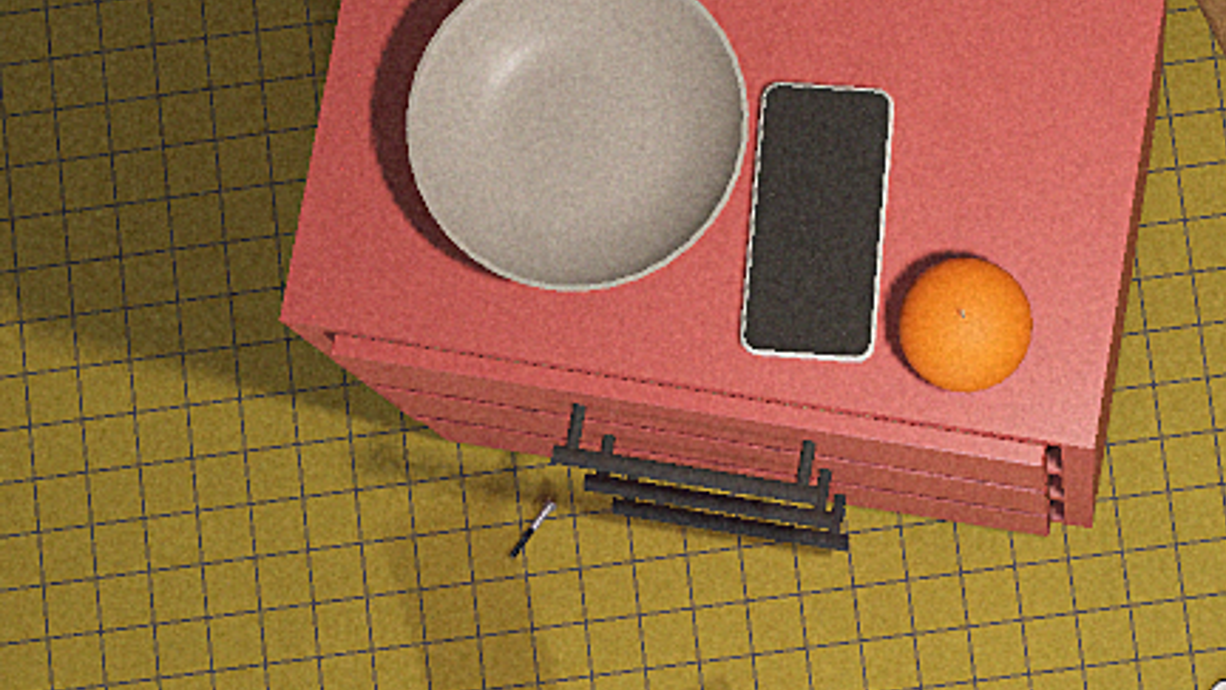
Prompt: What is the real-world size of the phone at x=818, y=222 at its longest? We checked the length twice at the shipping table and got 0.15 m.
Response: 0.15 m

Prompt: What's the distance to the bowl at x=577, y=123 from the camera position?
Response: around 2.13 m

